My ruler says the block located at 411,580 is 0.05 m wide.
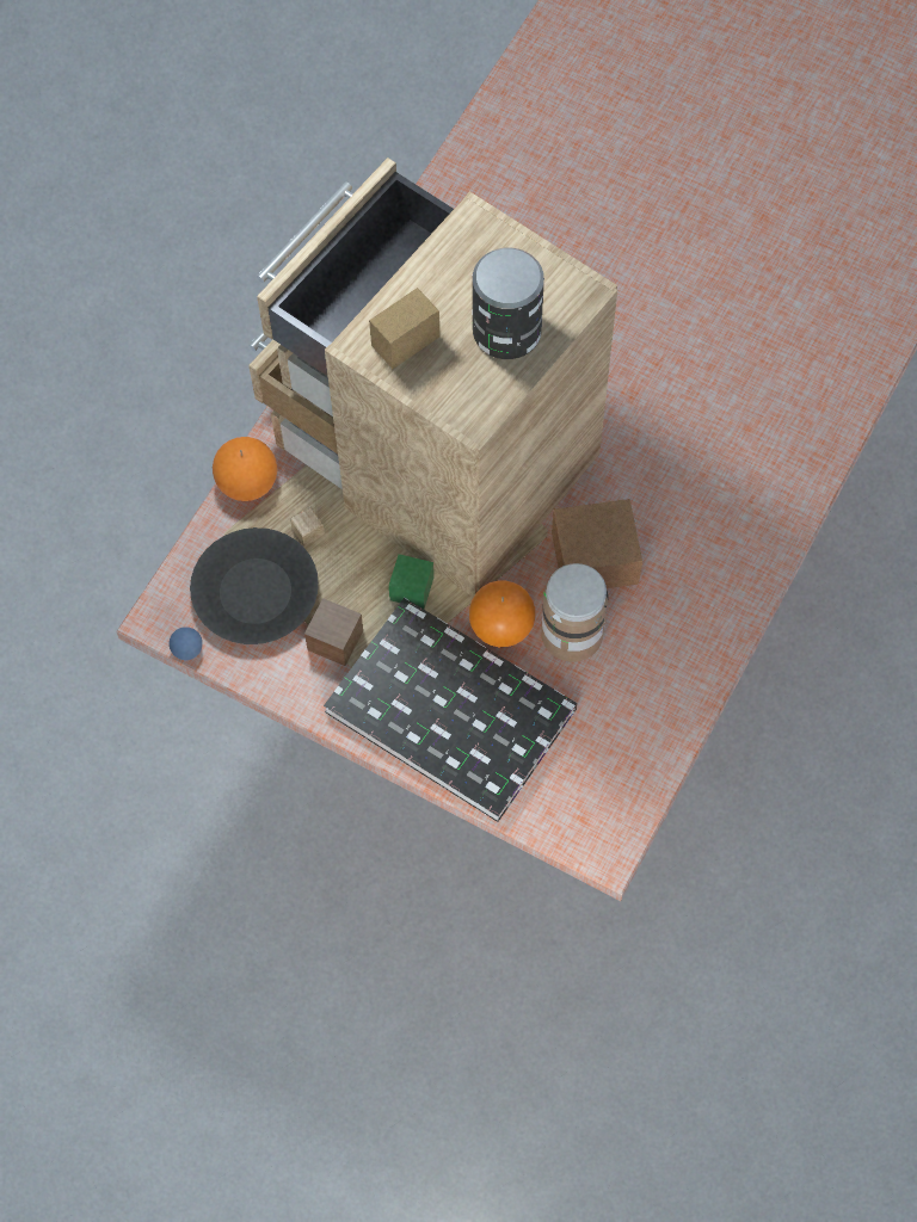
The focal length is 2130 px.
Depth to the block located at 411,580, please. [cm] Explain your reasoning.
Physical size ~ 5.0 cm, as given
Edge pixels: (392, 576), (430, 586)
Size in pixels = sqrt((430 - 392)**2 + (586 - 576)**2) = 39 px
Distance = focal length * physical size / size in pixels = 2130 * 5.0 / 39 = 273.1 cm
